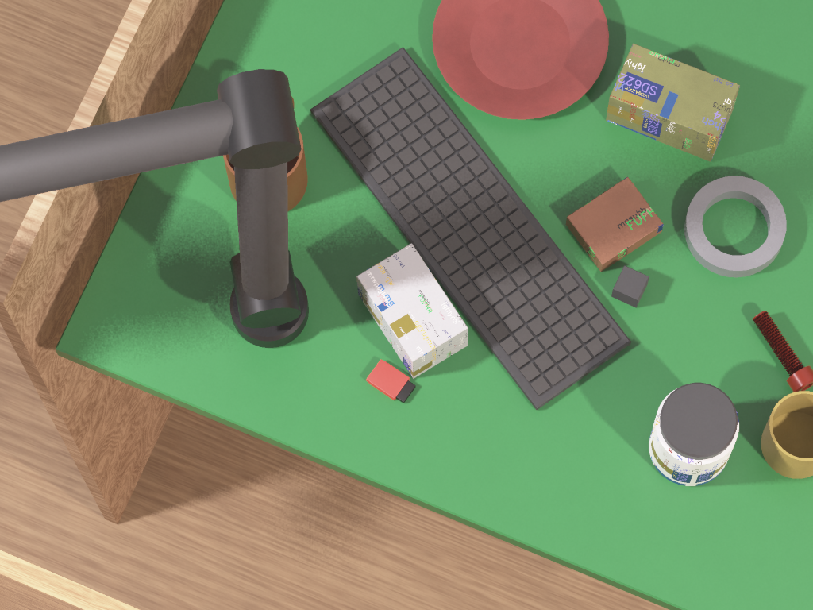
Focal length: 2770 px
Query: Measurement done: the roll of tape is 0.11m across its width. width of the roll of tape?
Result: 0.11m
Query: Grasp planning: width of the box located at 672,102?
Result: 0.13m
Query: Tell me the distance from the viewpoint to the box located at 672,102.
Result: 3.05m
